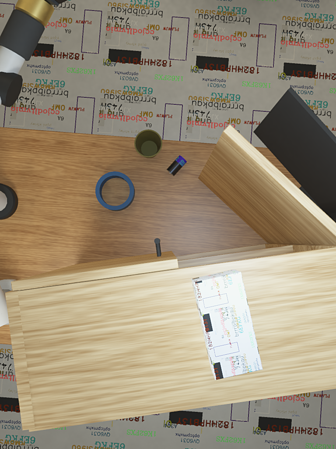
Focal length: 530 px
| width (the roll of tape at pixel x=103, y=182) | 9.8 centimetres |
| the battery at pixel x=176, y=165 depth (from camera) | 135.1 centimetres |
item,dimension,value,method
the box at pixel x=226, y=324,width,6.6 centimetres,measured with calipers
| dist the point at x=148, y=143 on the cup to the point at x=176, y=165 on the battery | 9.6 centimetres |
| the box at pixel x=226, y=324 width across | 6.6 centimetres |
